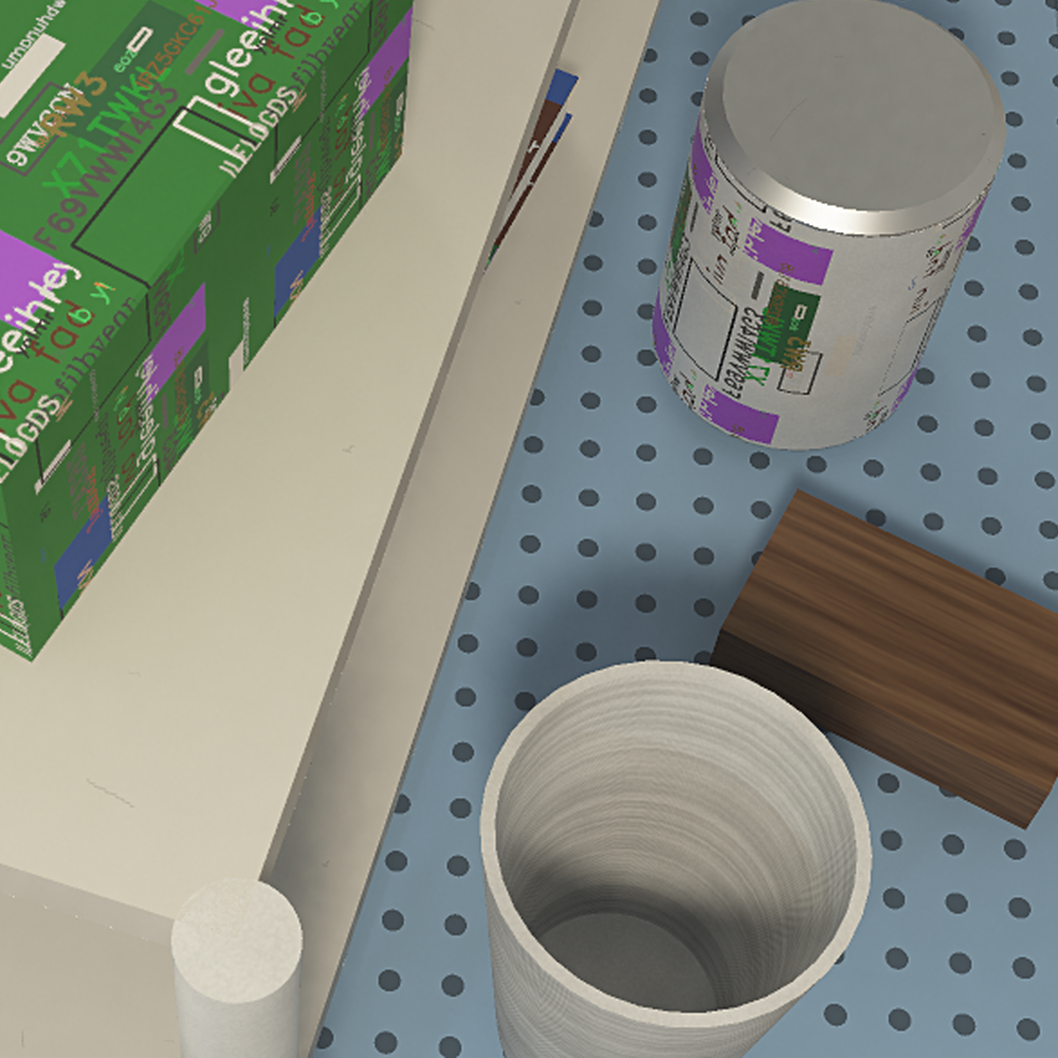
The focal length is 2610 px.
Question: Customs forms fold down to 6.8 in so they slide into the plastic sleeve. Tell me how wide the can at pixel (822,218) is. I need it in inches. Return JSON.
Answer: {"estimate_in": 2.8}

